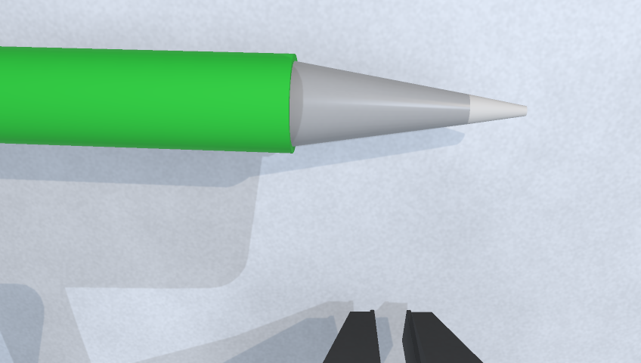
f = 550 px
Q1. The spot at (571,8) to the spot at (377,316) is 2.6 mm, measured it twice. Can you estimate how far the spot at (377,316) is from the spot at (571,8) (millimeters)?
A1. It looks closer to 66 mm, so I'd double-check that 2.6 mm.

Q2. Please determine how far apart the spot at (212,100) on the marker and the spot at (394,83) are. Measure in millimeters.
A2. 27 mm.

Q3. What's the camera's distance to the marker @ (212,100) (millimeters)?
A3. 80 mm.

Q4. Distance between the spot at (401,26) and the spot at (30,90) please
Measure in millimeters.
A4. 57 mm.

